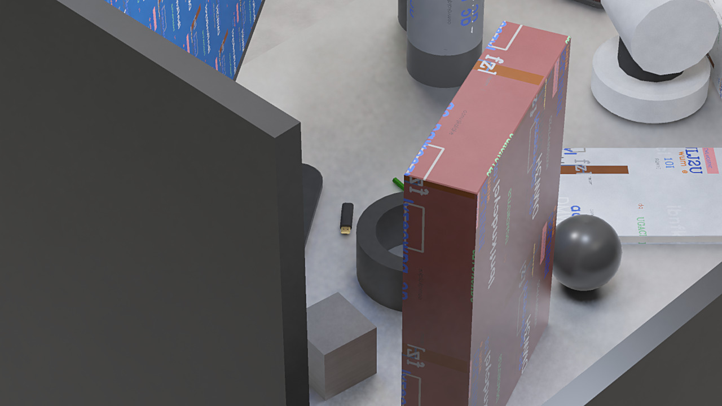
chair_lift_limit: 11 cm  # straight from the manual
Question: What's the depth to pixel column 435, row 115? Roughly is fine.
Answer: 192 cm

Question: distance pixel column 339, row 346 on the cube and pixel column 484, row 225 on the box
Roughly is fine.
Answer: 25 cm

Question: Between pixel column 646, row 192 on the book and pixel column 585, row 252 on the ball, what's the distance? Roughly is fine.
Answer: 16 cm

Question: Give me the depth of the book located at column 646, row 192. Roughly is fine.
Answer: 181 cm

